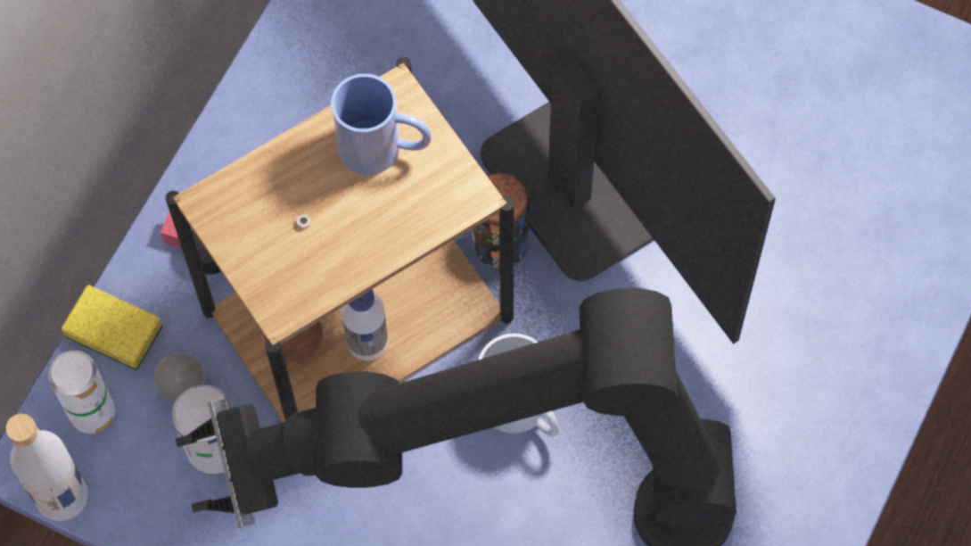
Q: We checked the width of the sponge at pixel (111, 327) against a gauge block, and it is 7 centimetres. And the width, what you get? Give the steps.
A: True span ~ 7.0 cm (your figure)
There's nothing to calculate: the width is 7.0 cm.
